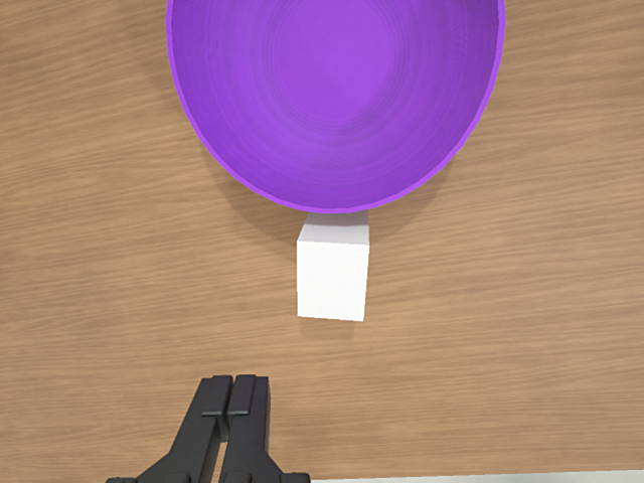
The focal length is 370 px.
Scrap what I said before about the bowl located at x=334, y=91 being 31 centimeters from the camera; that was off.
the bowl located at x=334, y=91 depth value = 23.9 centimeters.
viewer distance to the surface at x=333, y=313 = 23.9 centimeters.
